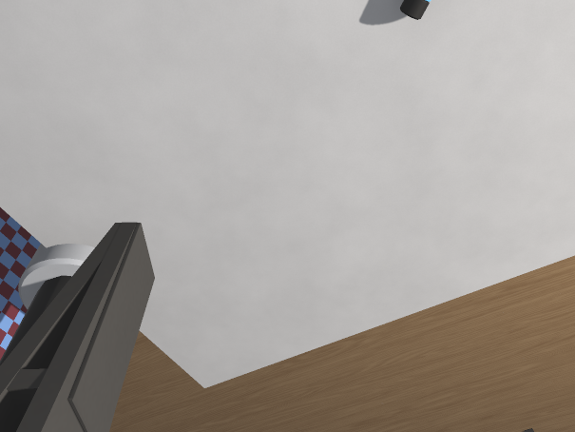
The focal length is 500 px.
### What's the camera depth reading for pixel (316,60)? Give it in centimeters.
30.5 cm

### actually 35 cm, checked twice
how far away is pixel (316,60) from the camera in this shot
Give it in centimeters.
35 cm

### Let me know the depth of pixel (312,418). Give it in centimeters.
229.4 cm

